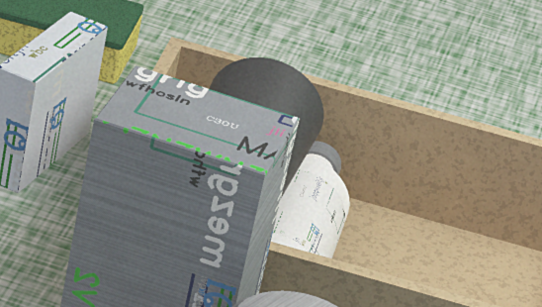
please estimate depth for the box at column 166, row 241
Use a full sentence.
The box at column 166, row 241 has a depth from the camera of 1.23m.
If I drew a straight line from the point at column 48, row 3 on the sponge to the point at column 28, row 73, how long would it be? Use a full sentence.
Taking depth into account, the point at column 48, row 3 on the sponge and the point at column 28, row 73 are 0.18m apart.
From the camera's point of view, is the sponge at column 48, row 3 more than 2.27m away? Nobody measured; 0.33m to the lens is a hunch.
No
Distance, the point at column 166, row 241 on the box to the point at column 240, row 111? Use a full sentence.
Between the point at column 166, row 241 on the box and the point at column 240, row 111, the distance is 0.08m.
